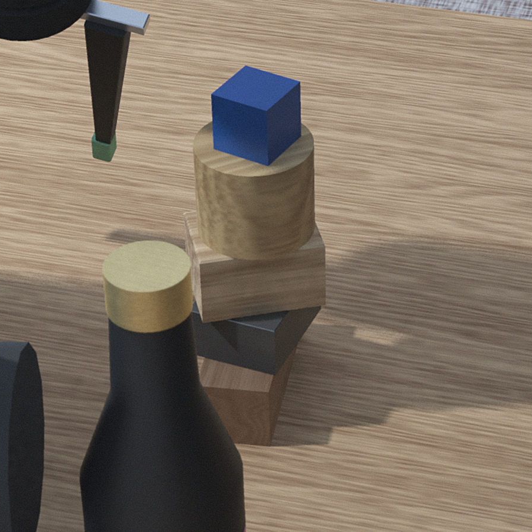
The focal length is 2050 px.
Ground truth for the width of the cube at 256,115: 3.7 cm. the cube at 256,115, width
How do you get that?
Actual size = 3.7 cm (from the question)
There's nothing to calculate: the width is 3.7 cm.
